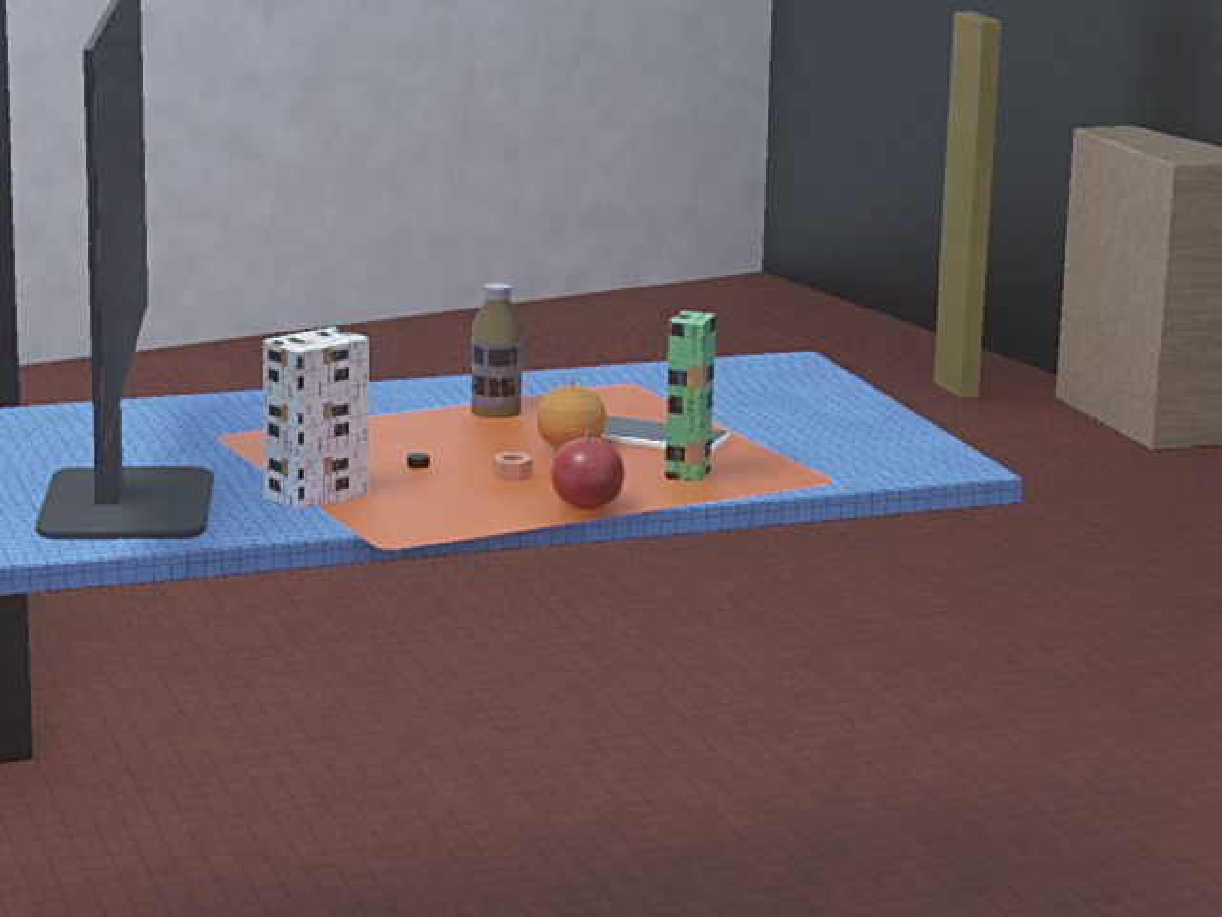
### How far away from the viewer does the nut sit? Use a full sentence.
The distance between the lens and the nut is 317 cm.

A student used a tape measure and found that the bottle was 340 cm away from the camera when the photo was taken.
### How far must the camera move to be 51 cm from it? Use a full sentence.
That would be 289 cm.

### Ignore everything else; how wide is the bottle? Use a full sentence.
For the bottle, the width is 6 cm.

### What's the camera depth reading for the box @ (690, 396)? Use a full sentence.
The range from the camera to the box @ (690, 396) is 318 cm.

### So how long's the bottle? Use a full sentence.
The true length of the bottle, not its pixel size, is 15 cm.

